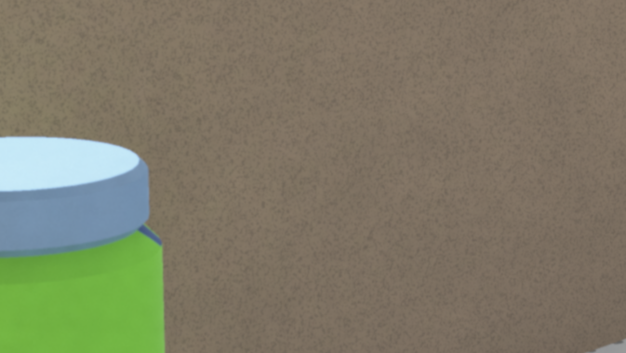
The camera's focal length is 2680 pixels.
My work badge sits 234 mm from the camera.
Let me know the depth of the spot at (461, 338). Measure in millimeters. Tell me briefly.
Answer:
The depth is 885 millimeters.
